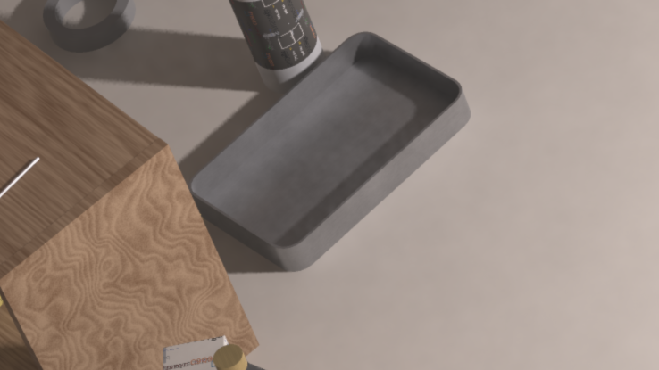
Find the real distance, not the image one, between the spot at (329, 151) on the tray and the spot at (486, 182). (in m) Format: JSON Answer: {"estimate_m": 0.2}
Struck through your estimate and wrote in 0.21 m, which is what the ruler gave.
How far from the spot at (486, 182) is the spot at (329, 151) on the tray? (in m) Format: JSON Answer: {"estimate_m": 0.21}
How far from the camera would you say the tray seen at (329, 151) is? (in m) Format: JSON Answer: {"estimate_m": 4.96}
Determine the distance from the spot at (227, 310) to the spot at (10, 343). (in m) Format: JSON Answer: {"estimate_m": 0.3}
